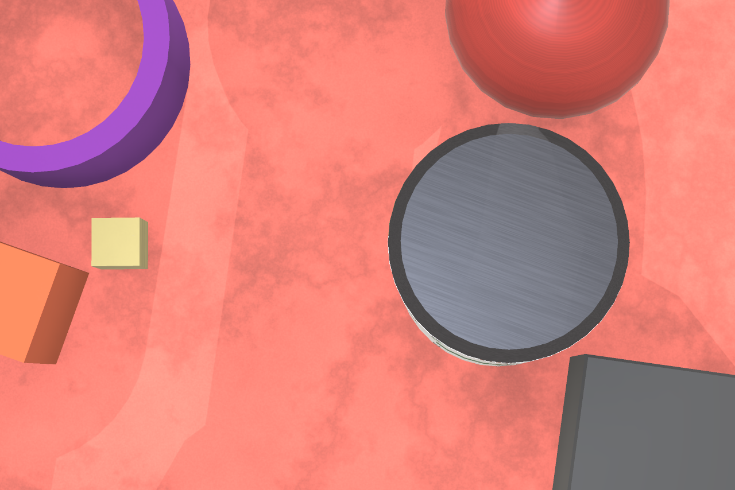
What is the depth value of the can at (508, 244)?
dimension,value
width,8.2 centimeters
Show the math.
Actual span = 8.2 cm (given)
Endpoints: (400, 293), (617, 192)
Span in the image = sqrt((617 - 400)^2 + (293 - 192)^2) = 239 px
Focal length ≈ 1670 px
Distance = focal length * actual span / span in the image = 1670 * 8.2 / 239 = 57.3 cm
